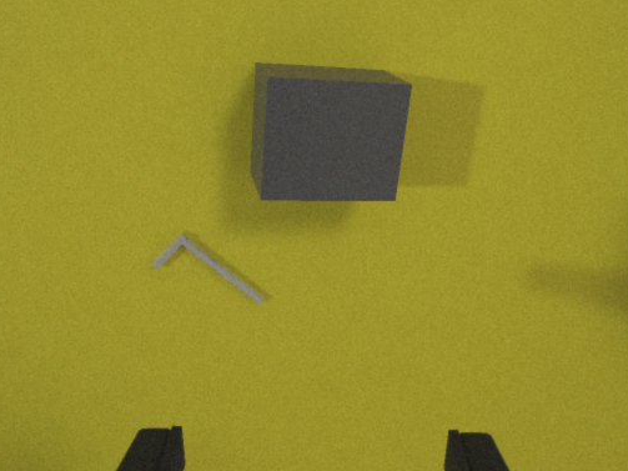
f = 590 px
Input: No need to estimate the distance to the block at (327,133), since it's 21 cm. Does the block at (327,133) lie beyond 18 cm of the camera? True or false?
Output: True
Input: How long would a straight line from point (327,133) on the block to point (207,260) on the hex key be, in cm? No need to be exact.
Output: About 8 cm
